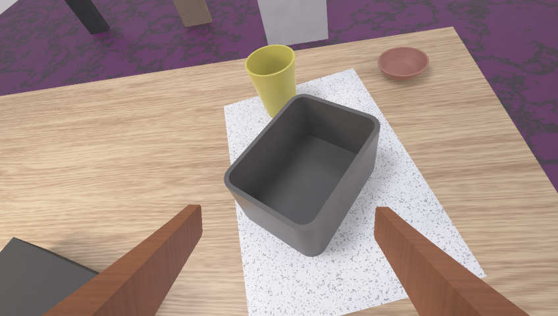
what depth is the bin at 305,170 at 39.8 centimeters
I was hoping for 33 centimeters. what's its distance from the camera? 39.8 centimeters
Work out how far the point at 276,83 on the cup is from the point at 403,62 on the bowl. 24.9 centimeters
